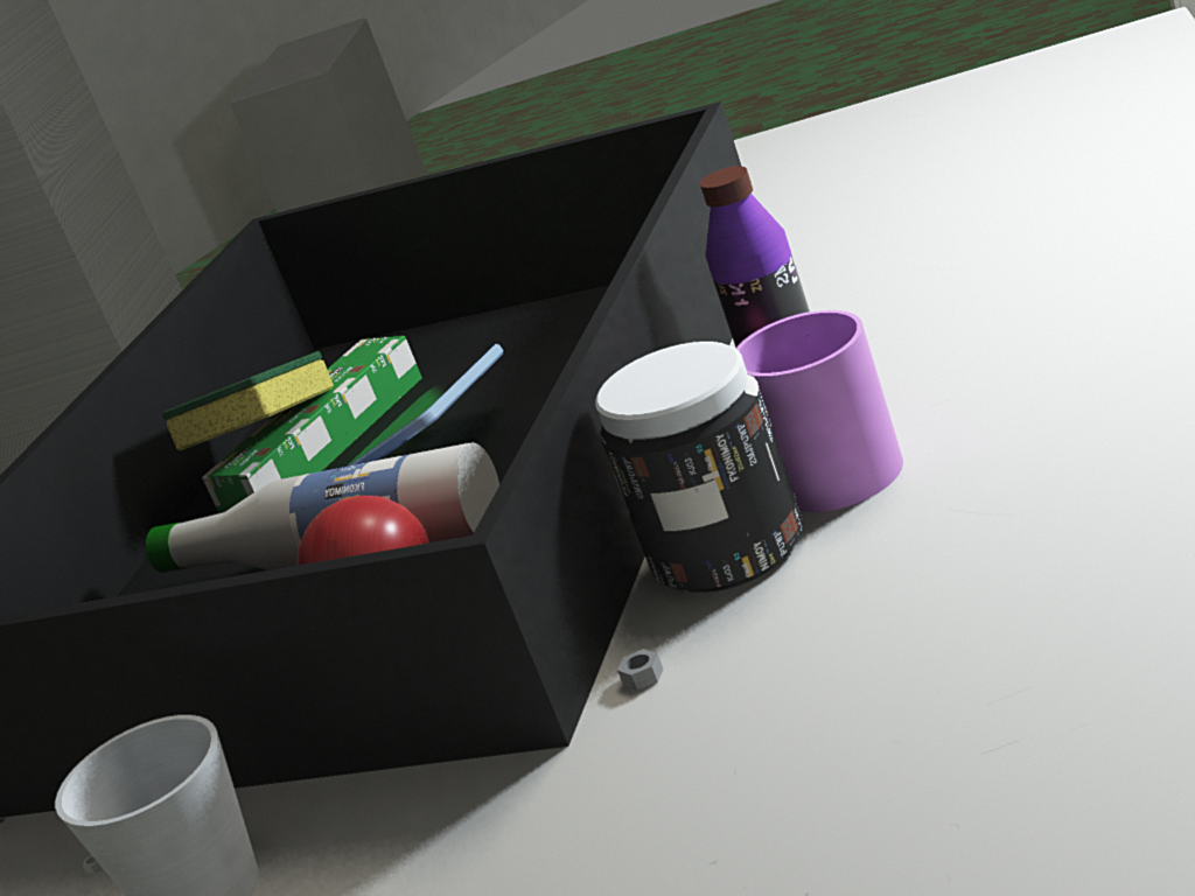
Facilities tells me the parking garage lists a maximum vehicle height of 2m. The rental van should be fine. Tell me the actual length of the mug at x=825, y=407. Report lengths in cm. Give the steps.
Distance from the camera ≈ 107.4 cm
Edges: (792, 317), (863, 499)
Size in pixels = √((863 − 792)² + (499 − 317)²) = 195 px
Focal length ≈ 1920 px
Actual size = distance from the camera × size in pixels ÷ focal length = 107.4 × 195 ÷ 1920 = 10.9 cm
